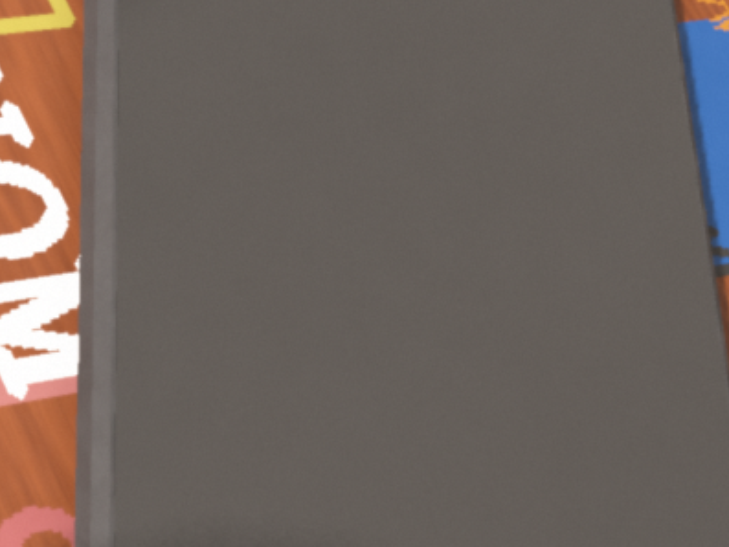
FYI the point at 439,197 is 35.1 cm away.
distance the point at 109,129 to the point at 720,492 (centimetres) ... 7.9
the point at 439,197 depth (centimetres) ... 35.1
